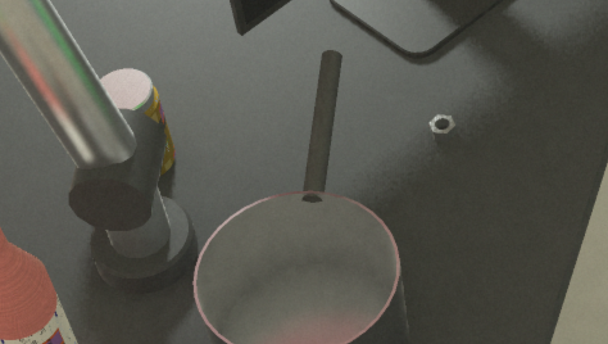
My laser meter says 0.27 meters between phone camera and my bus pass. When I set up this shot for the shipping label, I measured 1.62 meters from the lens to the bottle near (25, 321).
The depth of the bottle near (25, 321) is 1.62 meters.
